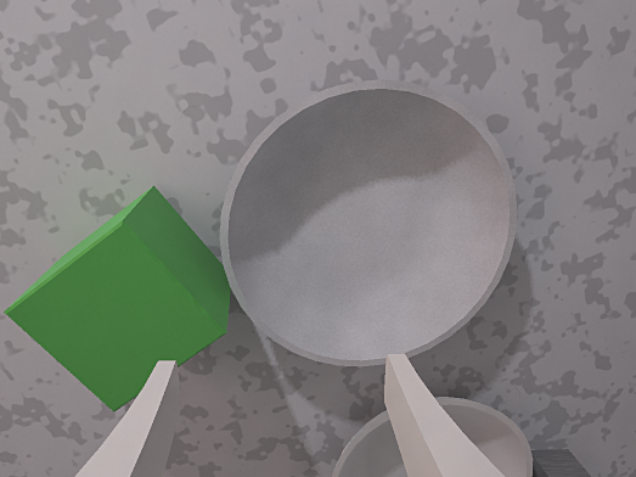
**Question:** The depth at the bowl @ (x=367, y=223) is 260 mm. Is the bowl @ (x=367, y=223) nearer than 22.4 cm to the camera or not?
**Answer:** No

